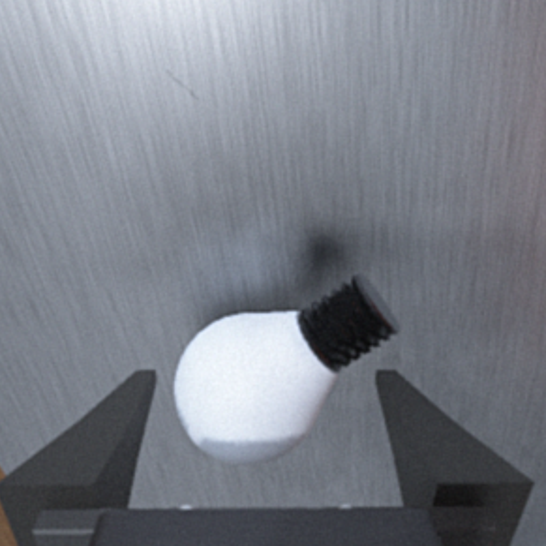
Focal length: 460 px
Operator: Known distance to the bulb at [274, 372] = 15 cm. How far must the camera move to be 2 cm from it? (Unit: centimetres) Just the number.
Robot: 13
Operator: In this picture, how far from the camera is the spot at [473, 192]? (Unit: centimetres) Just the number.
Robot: 16.9
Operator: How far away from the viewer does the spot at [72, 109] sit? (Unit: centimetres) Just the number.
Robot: 15.3
